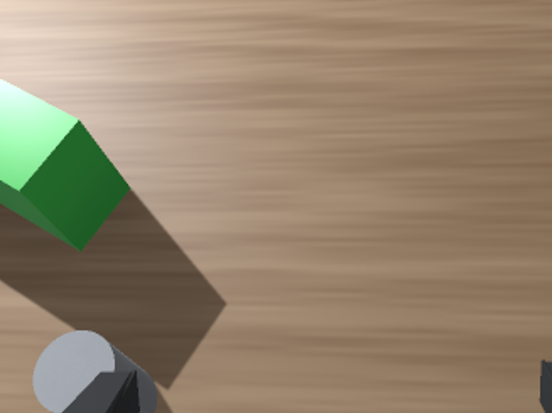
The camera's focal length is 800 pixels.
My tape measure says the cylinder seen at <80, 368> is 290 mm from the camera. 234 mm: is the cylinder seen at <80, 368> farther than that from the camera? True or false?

true

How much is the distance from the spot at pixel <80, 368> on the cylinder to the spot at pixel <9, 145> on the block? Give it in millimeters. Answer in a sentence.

The straight-line distance between the spot at pixel <80, 368> on the cylinder and the spot at pixel <9, 145> on the block is 97 mm.

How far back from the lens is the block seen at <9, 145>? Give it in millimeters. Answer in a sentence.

The range from the camera to the block seen at <9, 145> is 327 mm.

